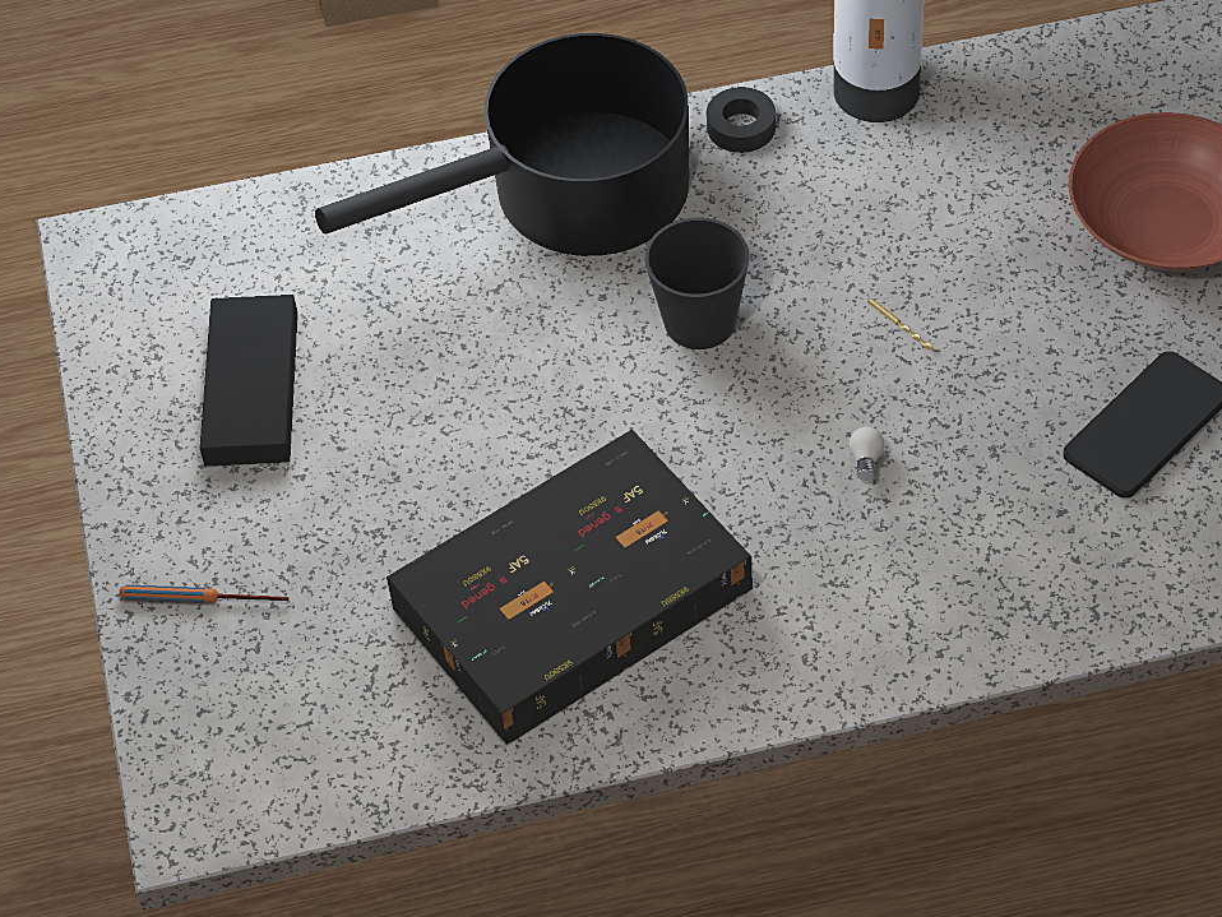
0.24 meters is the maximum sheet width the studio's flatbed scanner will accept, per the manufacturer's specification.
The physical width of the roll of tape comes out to 0.06 meters.
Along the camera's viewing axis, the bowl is 2.43 meters out.
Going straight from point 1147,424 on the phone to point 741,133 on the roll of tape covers 0.45 meters.
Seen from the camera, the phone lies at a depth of 2.28 meters.
